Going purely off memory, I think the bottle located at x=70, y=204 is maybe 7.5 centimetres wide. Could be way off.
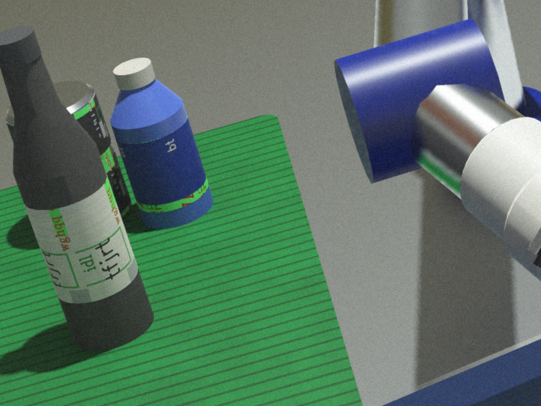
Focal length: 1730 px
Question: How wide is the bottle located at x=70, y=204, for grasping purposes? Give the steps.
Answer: Distance from the camera ≈ 117.5 cm
Opposite edges: (23, 201), (106, 173)
Apparent size = √((106 - 23)² + (201 - 173)²) = 88 px
Actual size = distance from the camera × apparent size / focal length = 117.5 × 88 / 1730 = 6.0 cm
